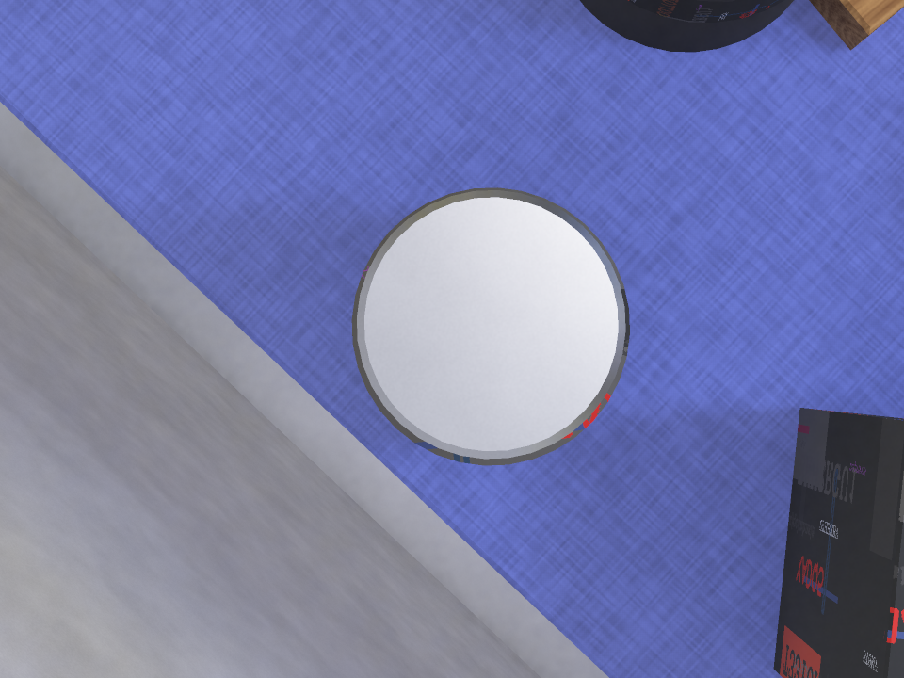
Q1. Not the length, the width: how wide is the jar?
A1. around 0.068m

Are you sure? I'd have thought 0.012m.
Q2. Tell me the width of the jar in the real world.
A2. around 0.068m

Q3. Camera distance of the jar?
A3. around 0.351m

